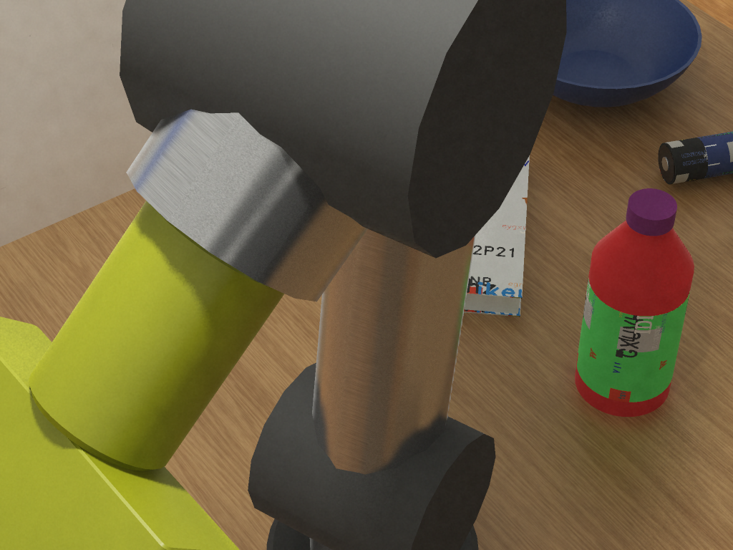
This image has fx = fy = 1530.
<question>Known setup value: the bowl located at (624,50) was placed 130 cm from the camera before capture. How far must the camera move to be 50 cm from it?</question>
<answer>80 cm</answer>
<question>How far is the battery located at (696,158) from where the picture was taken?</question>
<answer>about 116.1 cm</answer>
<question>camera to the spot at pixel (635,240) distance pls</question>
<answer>about 92.9 cm</answer>
